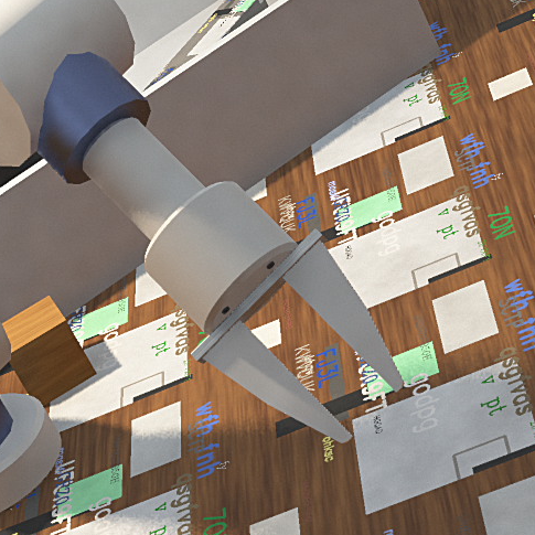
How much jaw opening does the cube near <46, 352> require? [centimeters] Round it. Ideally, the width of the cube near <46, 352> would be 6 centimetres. Approximately 5 centimetres
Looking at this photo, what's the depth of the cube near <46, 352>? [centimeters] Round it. Approximately 150 centimetres
